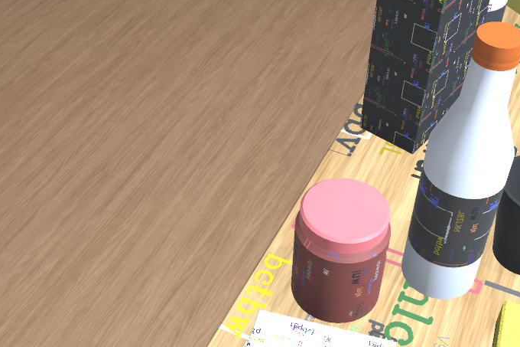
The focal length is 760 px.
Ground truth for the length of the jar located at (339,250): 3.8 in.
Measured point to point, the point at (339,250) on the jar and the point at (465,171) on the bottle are 3.5 in apart.
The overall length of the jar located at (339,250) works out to 3.8 in.
